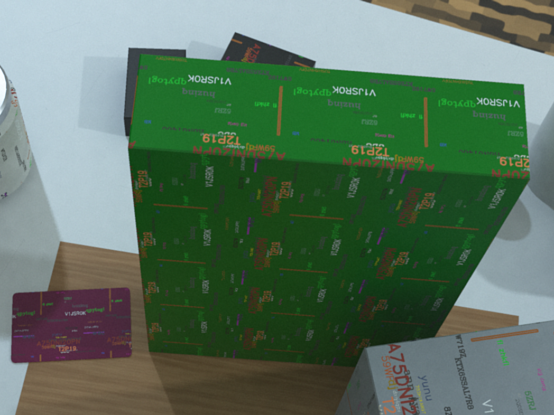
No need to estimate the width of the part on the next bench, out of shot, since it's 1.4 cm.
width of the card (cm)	5
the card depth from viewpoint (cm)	78
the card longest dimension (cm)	9
